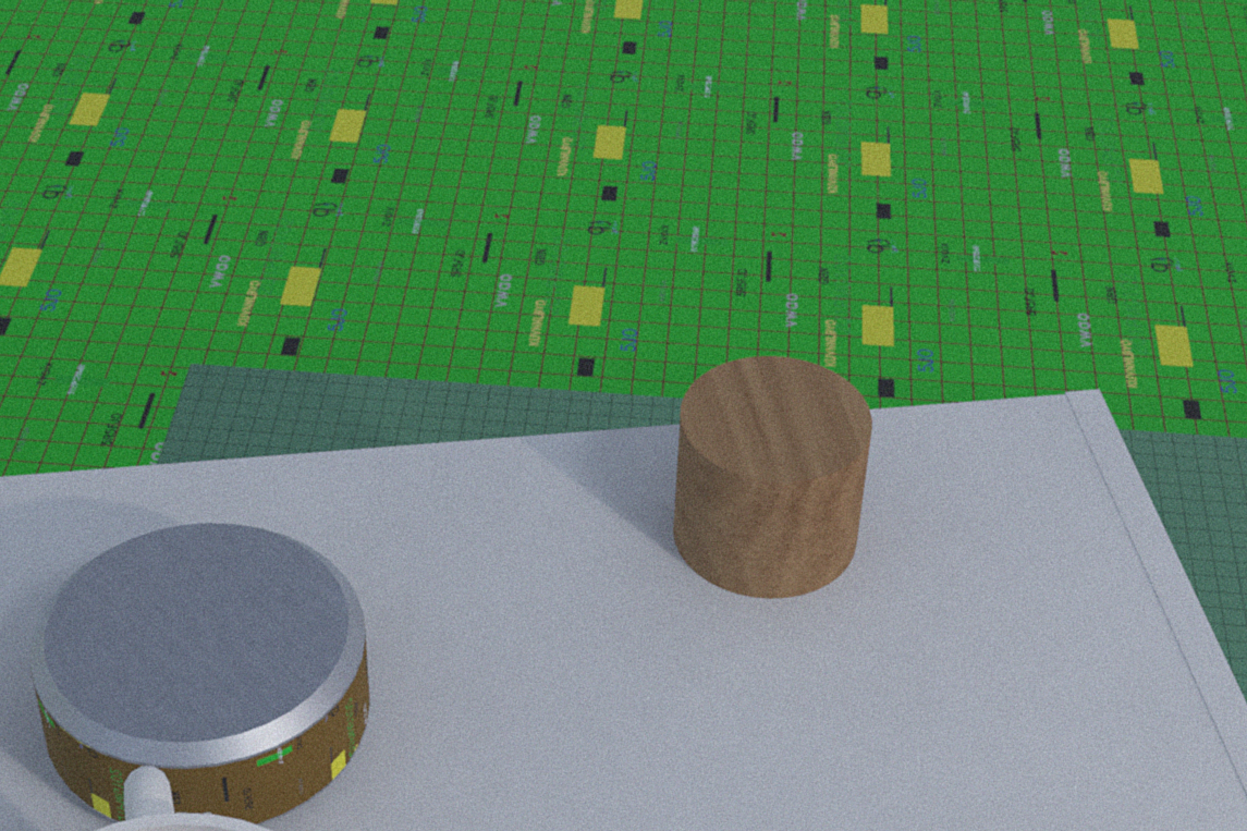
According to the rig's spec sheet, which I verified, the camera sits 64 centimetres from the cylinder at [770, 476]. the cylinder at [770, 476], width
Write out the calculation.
Distance from the camera = 64.0 cm (as stated)
Edges: (676, 469), (864, 485)
Apparent size = √((864 − 676)² + (485 − 469)²) = 189 px
Focal length ≈ 2320 px
Actual size = distance from the camera × apparent size ÷ focal length = 64.0 × 189 ÷ 2320 = 5.2 cm
